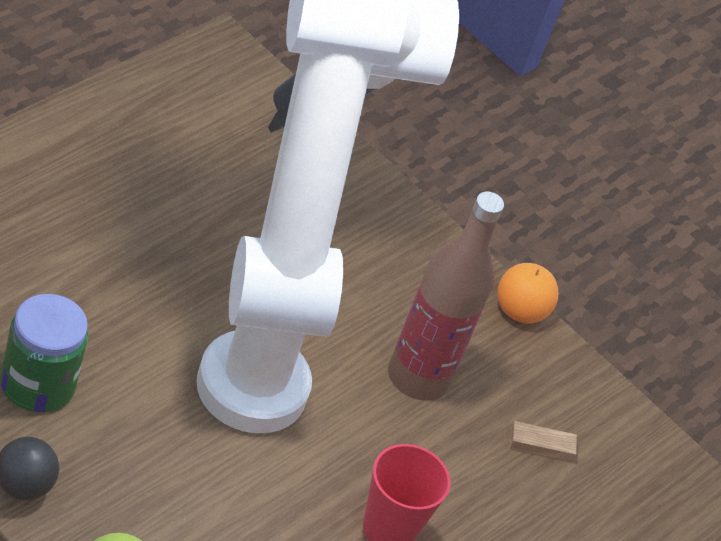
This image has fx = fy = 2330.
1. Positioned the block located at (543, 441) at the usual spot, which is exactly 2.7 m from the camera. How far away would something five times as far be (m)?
13.5
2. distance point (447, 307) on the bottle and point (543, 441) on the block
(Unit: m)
0.2
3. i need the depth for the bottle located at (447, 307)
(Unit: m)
2.6
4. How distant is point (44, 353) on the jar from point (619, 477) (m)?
0.7
